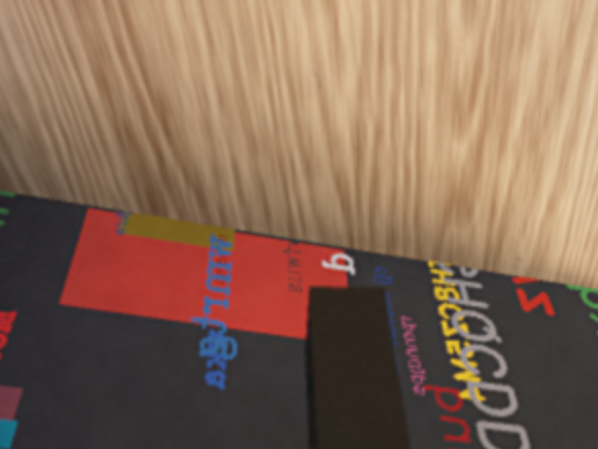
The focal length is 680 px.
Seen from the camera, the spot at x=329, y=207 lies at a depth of 19 centimetres.
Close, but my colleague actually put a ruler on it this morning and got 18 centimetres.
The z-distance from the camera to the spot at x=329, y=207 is 18 centimetres.
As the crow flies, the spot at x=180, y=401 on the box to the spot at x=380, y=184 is 7 centimetres.
